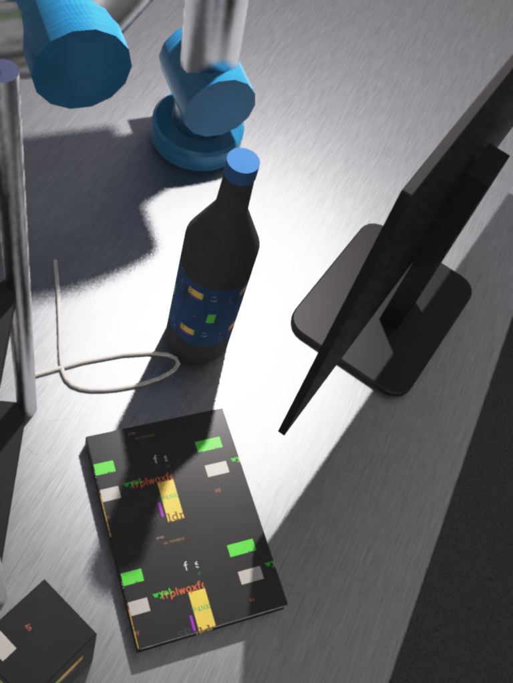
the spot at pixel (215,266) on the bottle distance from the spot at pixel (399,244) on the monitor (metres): 0.22
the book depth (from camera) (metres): 0.86
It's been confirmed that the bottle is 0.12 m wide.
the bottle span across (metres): 0.12
